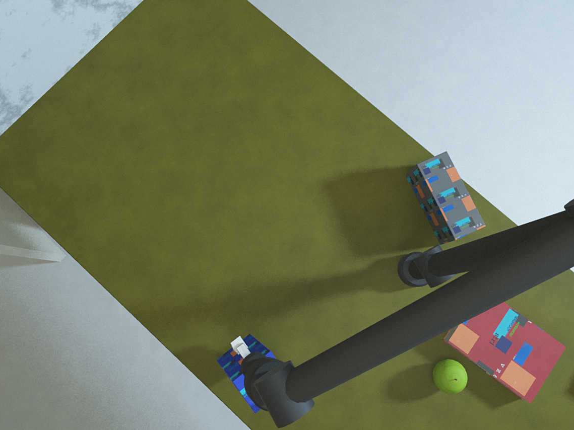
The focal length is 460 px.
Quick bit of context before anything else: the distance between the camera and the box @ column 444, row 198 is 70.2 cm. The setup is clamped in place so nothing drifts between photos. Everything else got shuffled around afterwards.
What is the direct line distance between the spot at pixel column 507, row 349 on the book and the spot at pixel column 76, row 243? 71.1 cm.
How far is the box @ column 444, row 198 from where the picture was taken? 70.2 cm.
